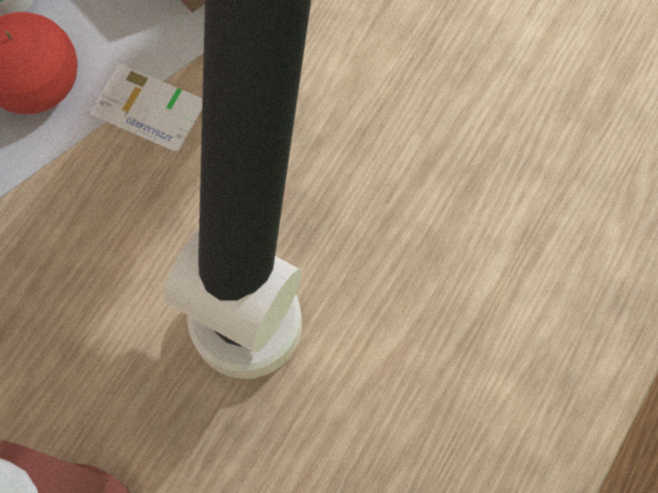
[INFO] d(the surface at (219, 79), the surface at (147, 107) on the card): 384 millimetres.
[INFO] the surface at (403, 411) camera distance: 793 millimetres.
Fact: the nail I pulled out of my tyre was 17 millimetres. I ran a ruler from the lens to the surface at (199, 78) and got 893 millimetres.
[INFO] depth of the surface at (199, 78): 893 millimetres.
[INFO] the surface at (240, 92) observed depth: 514 millimetres.
